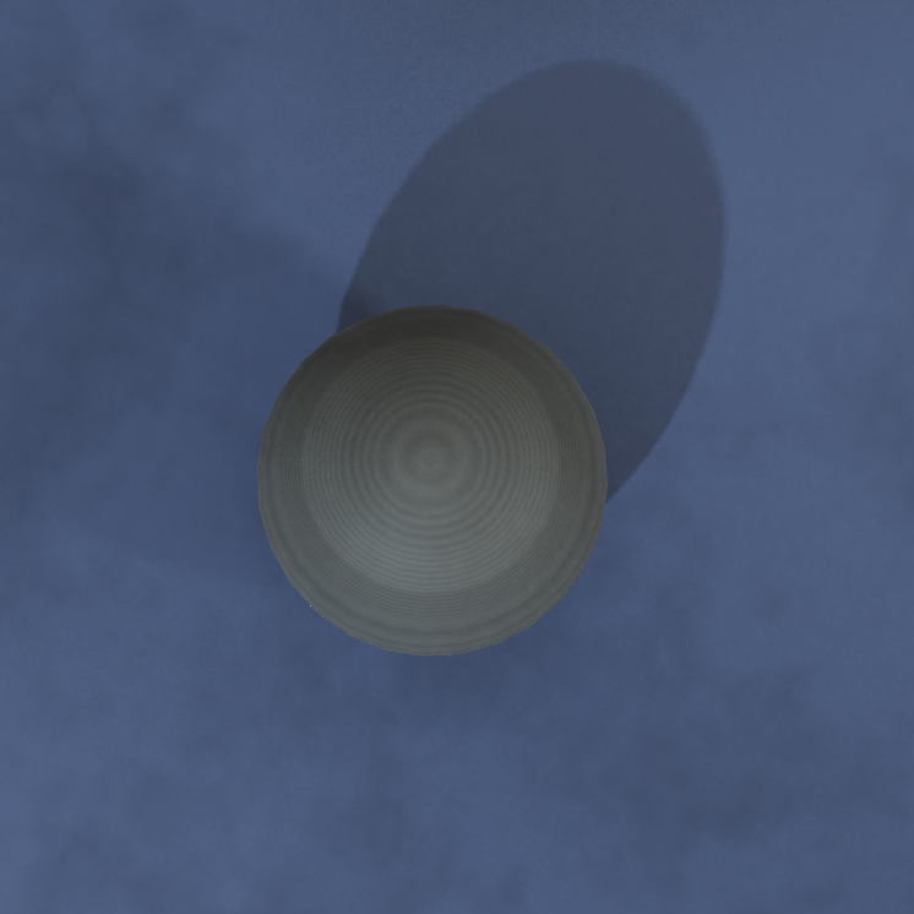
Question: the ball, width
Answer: About 5.3 centimetres

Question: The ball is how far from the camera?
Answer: About 56.5 centimetres

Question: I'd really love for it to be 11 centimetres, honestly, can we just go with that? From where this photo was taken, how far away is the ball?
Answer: About 56.5 centimetres

